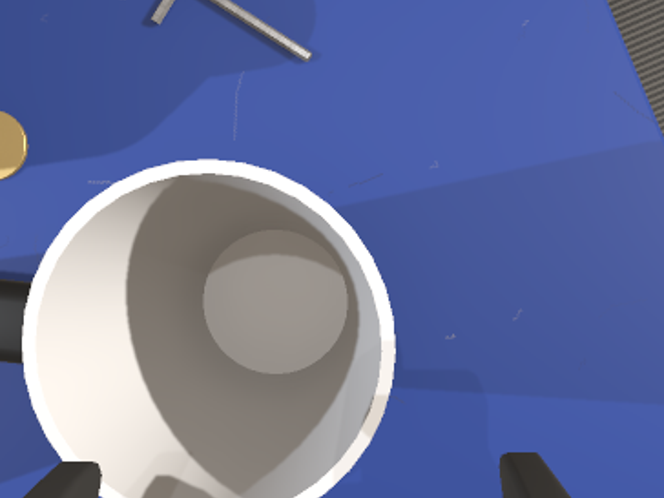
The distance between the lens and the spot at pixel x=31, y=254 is 10.4 in.
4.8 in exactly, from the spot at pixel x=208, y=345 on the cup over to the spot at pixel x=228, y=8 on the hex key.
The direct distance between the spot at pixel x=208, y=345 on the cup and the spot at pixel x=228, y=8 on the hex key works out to 4.8 in.
